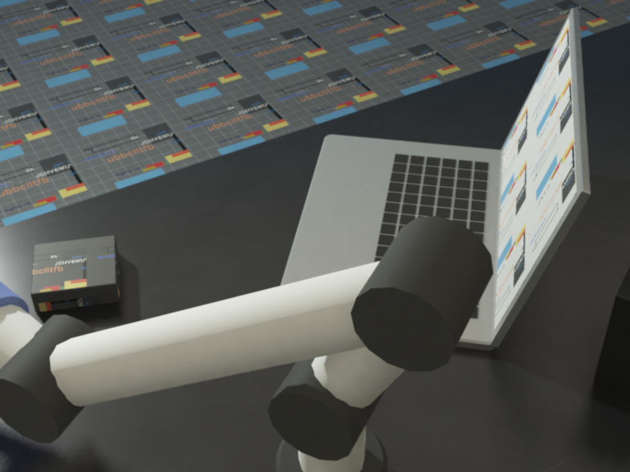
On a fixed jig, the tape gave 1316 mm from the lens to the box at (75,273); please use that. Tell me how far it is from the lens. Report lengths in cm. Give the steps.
Distance ≈ 131.6 cm (given)
Answer: 131.6 cm
